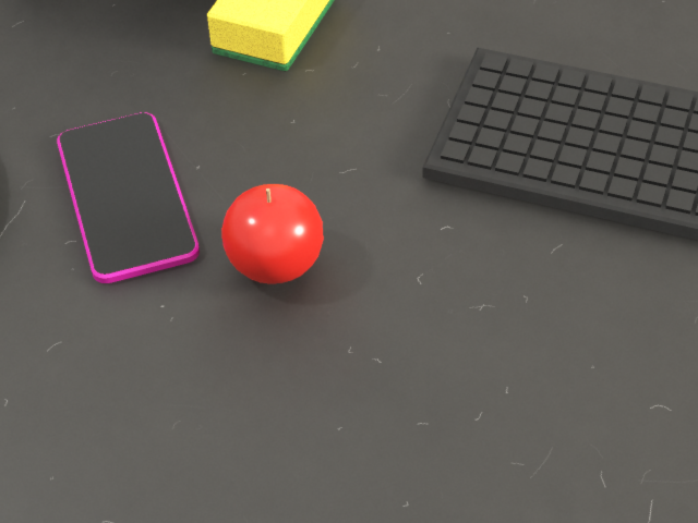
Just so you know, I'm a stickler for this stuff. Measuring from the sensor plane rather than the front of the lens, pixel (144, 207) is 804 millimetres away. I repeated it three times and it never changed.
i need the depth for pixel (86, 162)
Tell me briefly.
The distance between the lens and pixel (86, 162) is 830 millimetres.
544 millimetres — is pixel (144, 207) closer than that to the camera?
No
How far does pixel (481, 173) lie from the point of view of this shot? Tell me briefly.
The z-distance from the camera to pixel (481, 173) is 806 millimetres.
